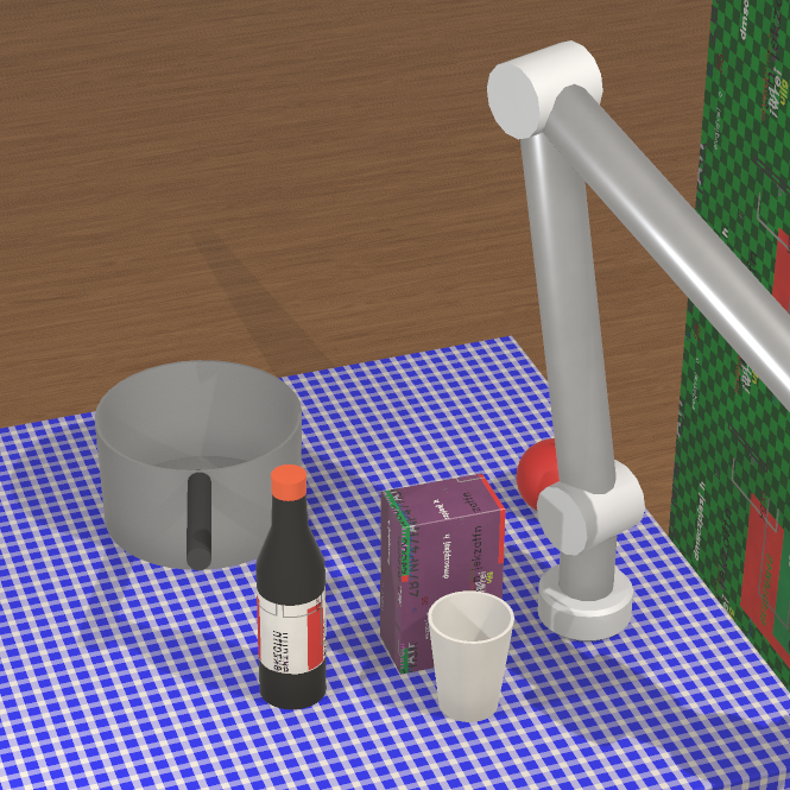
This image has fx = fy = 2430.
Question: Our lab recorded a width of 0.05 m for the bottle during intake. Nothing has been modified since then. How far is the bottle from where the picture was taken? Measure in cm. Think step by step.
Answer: Real size = 5.0 cm (from the question)
Opposite edges: (257, 587), (325, 586)
Size in the image = sqrt((325 - 257)^2 + (587 - 586)^2) = 68 px
Depth = focal length * real size / size in the image = 2430 * 5.0 / 68 = 178.7 cm
